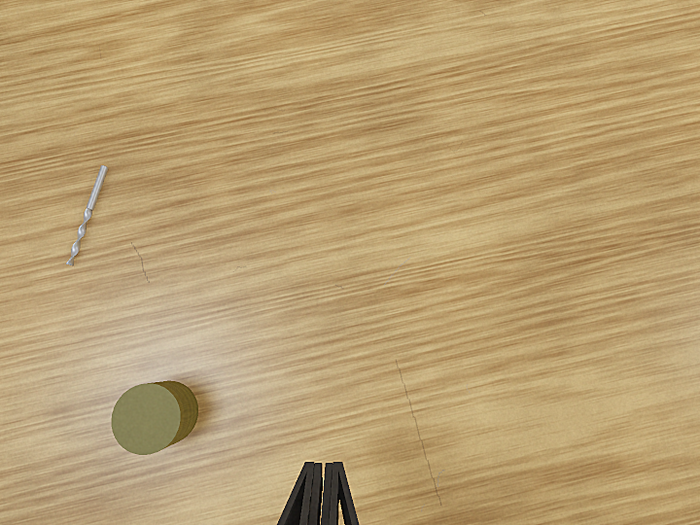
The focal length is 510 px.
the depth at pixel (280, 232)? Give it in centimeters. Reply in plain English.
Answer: It's roughly 24.9 cm from the lens.
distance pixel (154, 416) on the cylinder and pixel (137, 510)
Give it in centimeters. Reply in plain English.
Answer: About 5.2 cm.
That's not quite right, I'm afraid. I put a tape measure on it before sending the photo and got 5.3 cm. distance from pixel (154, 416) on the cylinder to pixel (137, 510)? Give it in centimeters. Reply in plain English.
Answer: Straight line: 5.3 cm.
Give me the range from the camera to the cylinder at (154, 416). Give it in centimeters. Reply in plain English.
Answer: 21.3 cm.
